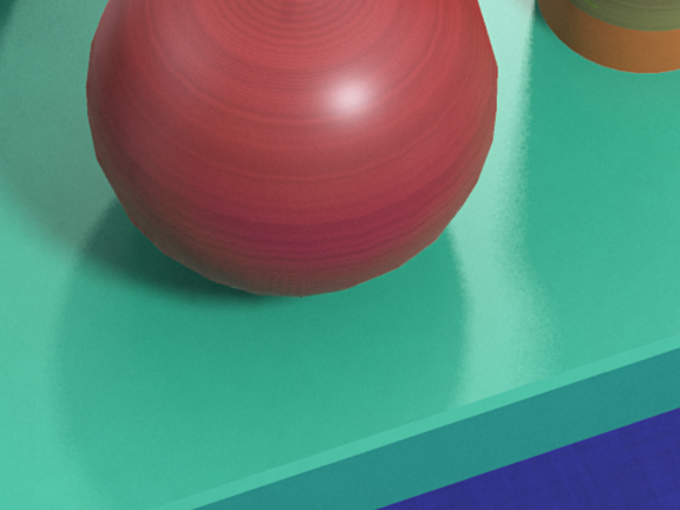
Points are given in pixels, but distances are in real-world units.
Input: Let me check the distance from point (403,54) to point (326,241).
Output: about 3.9 centimeters
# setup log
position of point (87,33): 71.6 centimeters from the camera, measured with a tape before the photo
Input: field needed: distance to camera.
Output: 71.6 centimeters
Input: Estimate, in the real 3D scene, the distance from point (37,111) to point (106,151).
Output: about 6.4 centimeters
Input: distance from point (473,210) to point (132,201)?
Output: about 8.6 centimeters
